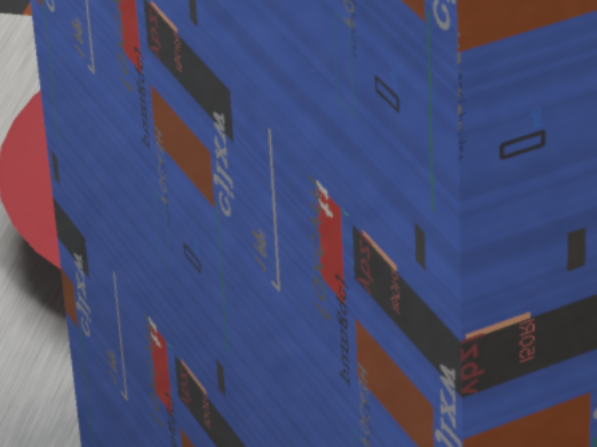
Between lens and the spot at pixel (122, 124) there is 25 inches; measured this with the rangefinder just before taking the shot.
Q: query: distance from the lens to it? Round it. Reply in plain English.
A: Based on your figure, 25 inches.
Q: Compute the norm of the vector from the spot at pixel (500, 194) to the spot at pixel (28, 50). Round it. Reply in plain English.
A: 19 inches
